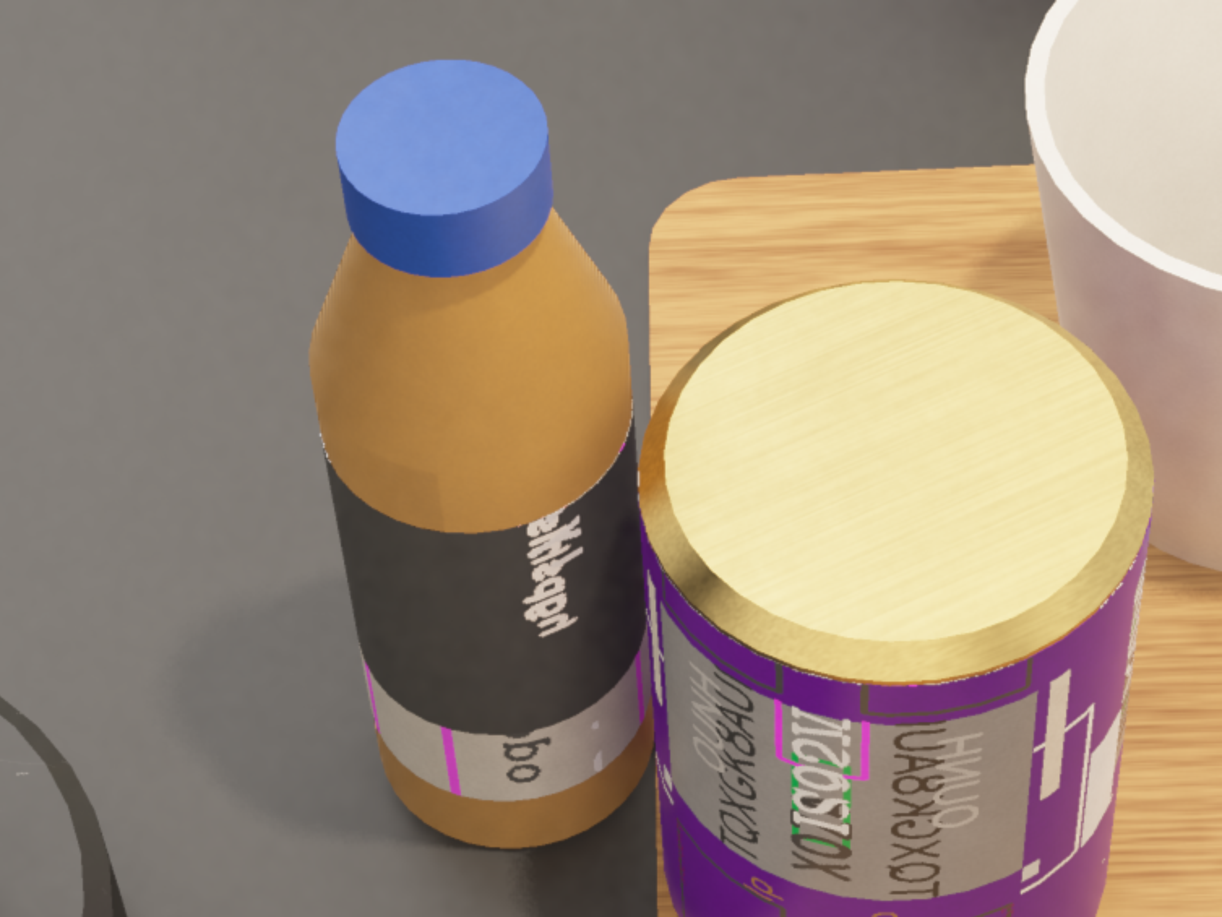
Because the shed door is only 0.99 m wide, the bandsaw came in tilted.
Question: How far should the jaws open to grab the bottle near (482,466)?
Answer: 0.047 m.

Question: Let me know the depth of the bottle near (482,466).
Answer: 0.516 m.

